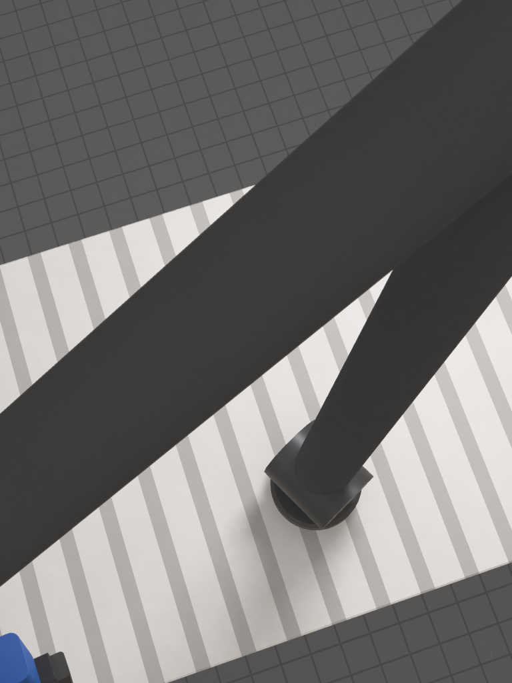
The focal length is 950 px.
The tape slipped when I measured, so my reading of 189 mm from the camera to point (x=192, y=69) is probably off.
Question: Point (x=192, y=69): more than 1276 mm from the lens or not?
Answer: yes

